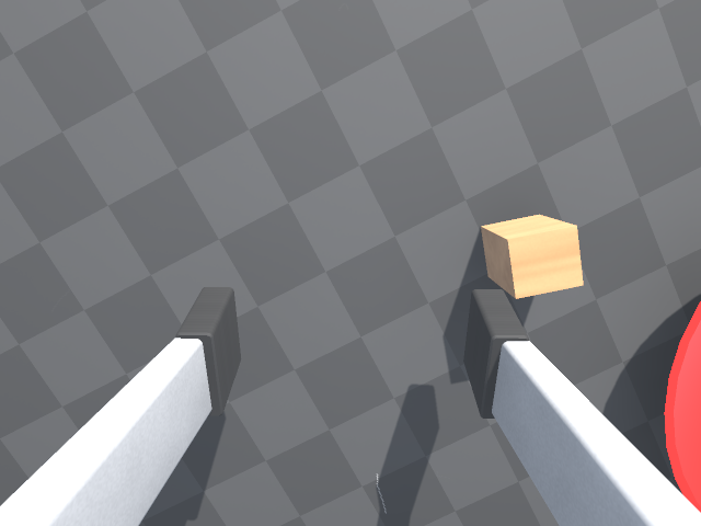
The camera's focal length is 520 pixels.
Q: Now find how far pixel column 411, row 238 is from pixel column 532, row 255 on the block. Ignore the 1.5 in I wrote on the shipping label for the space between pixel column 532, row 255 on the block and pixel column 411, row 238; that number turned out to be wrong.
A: approximately 1.7 in
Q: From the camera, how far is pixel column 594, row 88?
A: approximately 6.7 in
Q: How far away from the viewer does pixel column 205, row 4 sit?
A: approximately 6.3 in
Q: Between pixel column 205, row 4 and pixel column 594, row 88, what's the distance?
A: approximately 5 in
